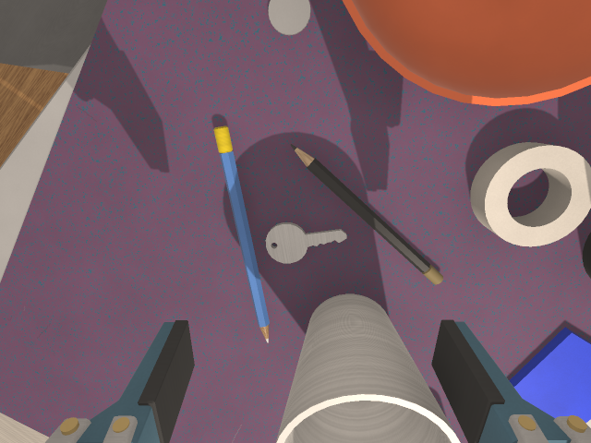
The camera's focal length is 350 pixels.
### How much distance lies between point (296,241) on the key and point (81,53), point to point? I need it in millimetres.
801 mm

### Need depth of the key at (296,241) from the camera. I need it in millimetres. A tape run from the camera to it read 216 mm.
216 mm

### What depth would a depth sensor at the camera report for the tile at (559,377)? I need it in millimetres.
229 mm

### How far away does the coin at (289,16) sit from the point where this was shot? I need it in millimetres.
180 mm

